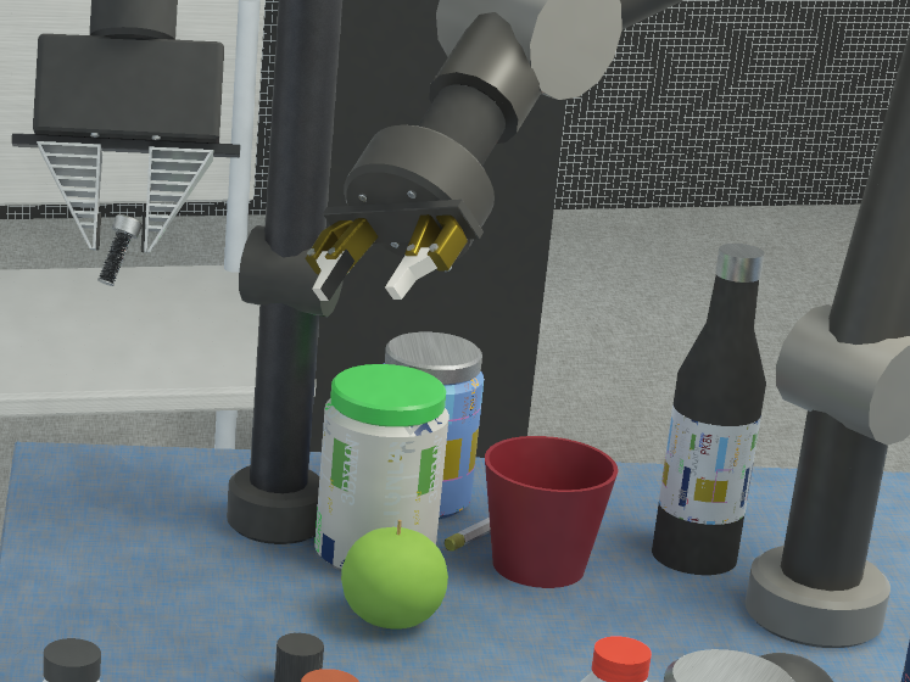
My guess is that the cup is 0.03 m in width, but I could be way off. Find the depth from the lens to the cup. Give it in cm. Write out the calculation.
Physical size ≈ 7.7 cm
Edges: (489, 512), (603, 512)
Size in pixels = 603 - 489 = 114 px
Focal length ≈ 2290 px
Depth = focal length * physical size / size in pixels = 2290 * 7.7 / 114 = 154.7 cm
